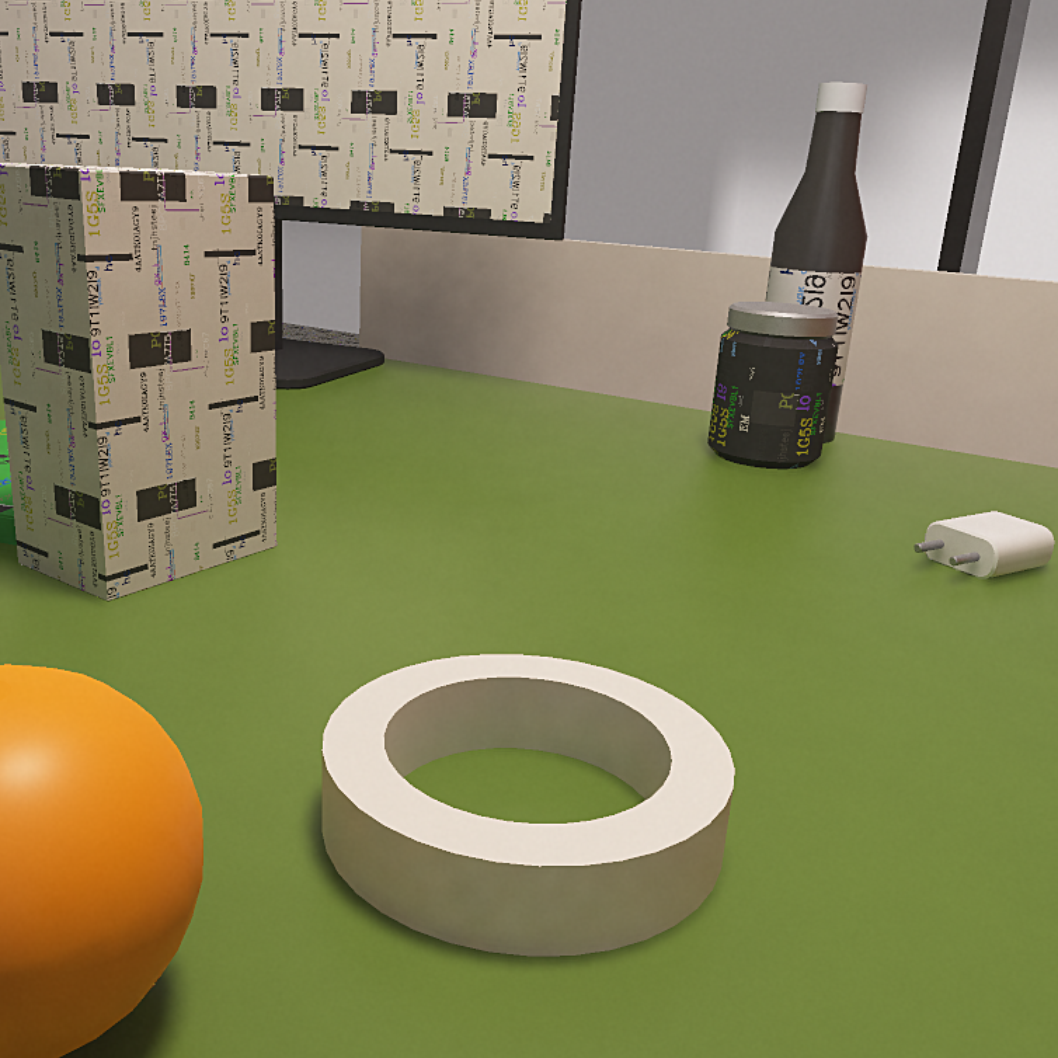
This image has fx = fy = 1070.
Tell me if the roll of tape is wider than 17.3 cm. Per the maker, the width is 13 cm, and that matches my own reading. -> No
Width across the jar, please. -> 9 cm
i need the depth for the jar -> 85 cm
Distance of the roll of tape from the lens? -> 30.7 cm
